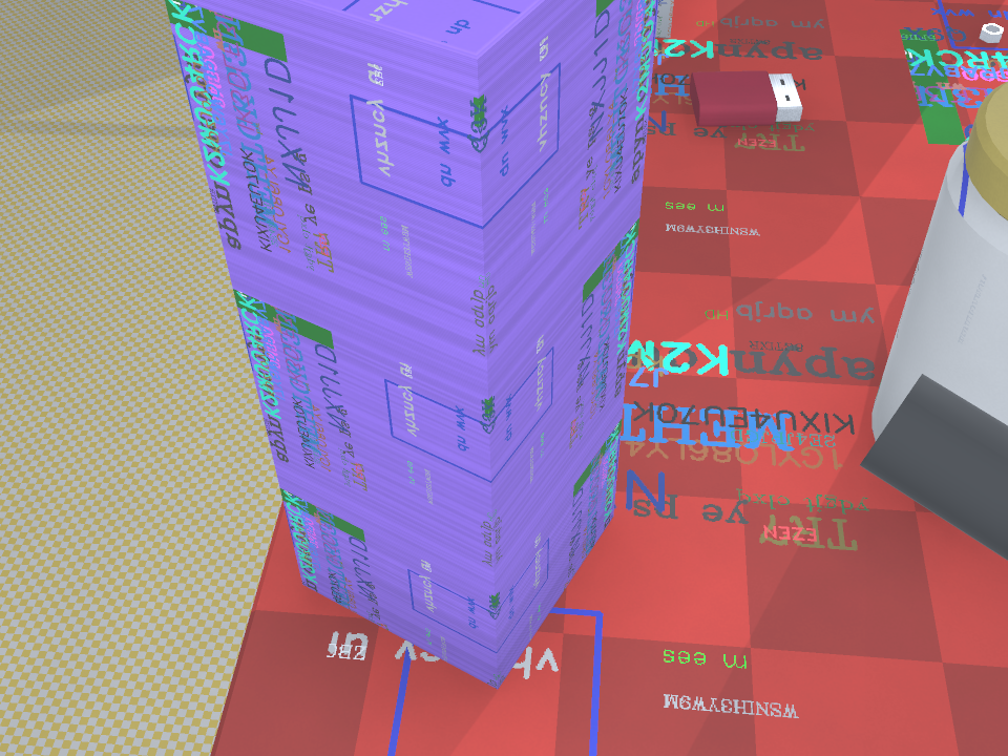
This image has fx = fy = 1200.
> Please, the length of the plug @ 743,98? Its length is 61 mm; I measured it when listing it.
From what you told me, 61 mm.
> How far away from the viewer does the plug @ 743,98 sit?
673 mm.
